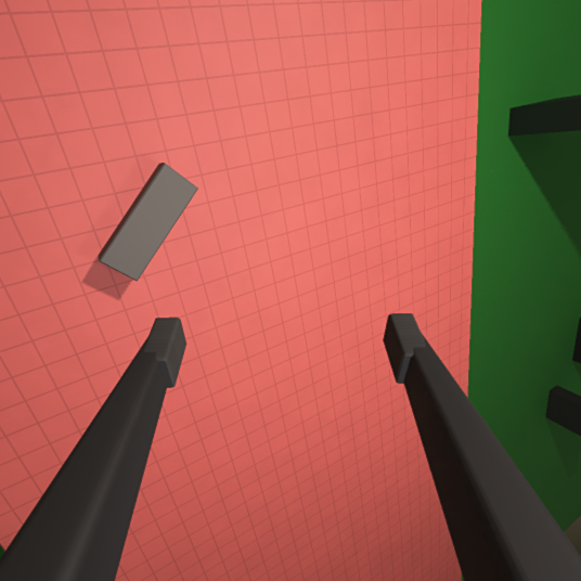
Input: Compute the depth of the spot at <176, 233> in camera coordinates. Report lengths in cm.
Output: 38.7 centimeters
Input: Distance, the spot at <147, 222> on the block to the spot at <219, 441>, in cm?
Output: 30.7 centimeters
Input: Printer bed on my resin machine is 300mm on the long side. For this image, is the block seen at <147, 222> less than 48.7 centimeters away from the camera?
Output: yes
